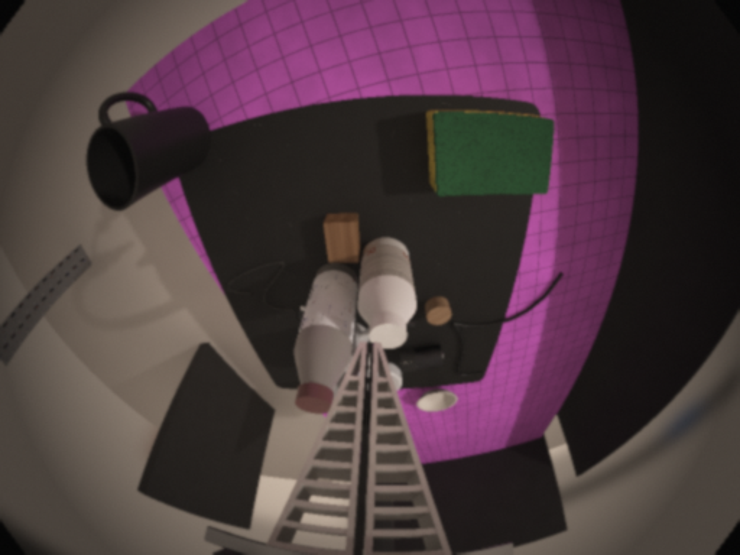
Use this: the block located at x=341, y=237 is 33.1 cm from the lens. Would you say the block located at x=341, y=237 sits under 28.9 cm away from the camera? no
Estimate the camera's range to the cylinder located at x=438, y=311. 40.4 cm
